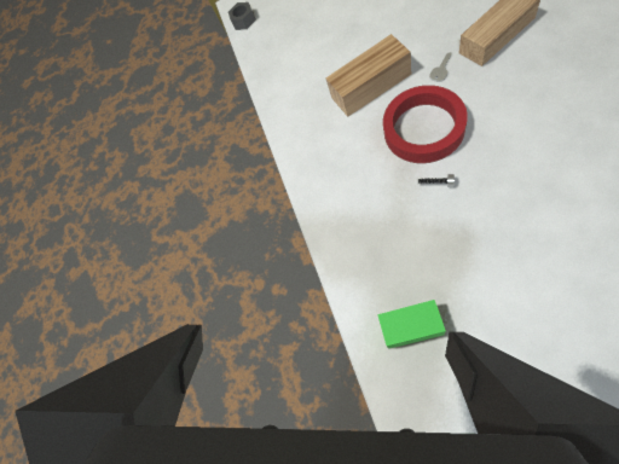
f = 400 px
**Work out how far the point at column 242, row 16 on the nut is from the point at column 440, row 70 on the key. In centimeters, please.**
33.7

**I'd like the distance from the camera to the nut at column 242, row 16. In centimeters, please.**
65.2

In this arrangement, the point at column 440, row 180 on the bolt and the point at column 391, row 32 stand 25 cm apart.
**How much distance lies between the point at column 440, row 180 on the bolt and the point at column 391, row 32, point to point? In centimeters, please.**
25

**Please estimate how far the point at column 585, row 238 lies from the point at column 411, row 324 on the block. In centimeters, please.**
19.7

